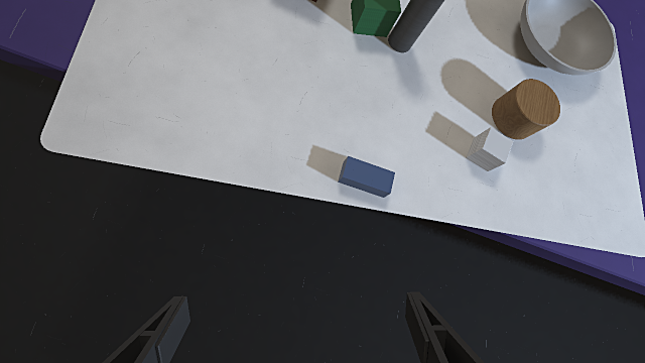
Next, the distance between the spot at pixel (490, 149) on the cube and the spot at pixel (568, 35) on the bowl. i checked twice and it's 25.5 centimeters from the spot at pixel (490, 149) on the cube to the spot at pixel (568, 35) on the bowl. I get 25.5 centimeters.
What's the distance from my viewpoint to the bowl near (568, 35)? 48.8 centimeters from the camera.
